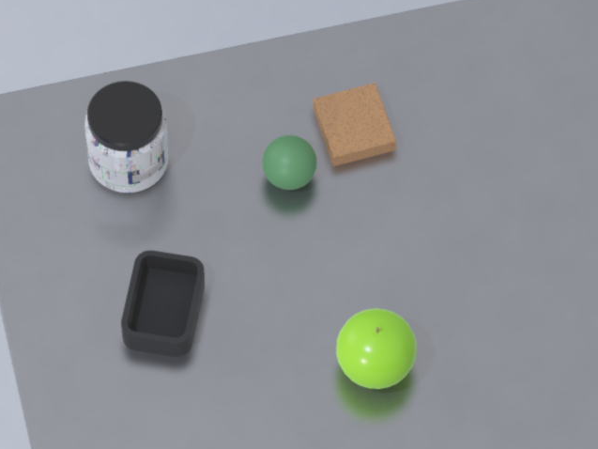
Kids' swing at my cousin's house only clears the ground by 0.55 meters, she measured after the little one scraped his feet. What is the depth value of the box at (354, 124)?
3.58 meters
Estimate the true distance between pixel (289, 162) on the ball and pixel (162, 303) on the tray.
0.2 meters
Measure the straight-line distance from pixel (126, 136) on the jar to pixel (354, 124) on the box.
0.25 meters
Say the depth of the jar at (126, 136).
3.48 meters
